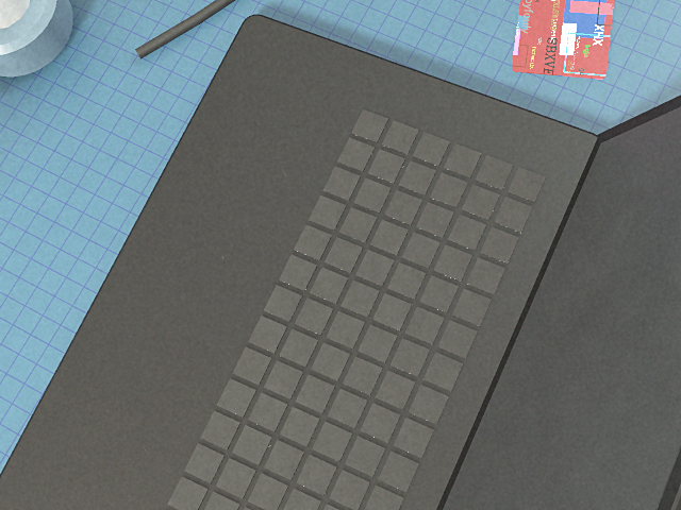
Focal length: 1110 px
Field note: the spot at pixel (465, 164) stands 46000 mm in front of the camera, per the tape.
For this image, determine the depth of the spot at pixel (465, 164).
It looks closer to 618 mm, so I'd double-check that 46000 mm.
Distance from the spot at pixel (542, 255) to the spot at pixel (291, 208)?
141 mm
